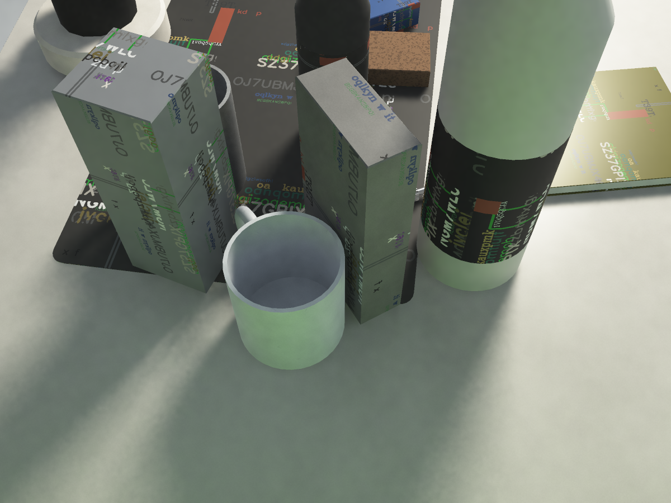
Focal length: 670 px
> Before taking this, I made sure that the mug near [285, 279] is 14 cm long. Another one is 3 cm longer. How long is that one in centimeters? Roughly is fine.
17 cm.
